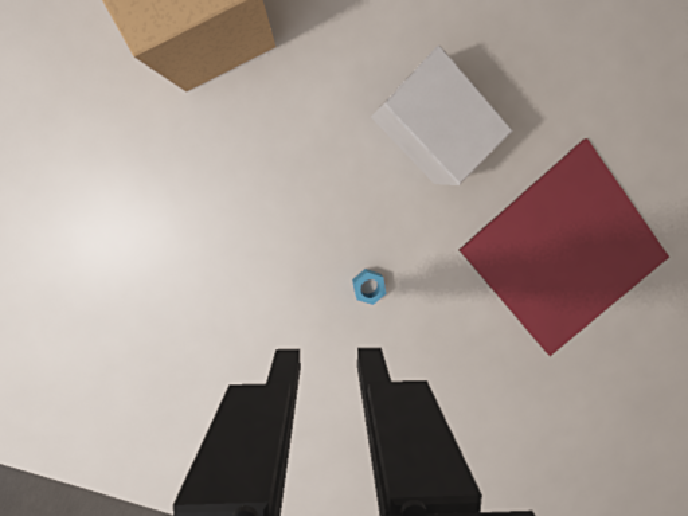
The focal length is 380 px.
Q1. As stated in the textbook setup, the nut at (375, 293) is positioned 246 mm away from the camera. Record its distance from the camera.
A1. I'll go with the given 246 mm.

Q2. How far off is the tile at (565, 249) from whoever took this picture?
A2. The depth is 253 mm.

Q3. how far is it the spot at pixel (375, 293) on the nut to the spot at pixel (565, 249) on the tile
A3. I get 130 mm.

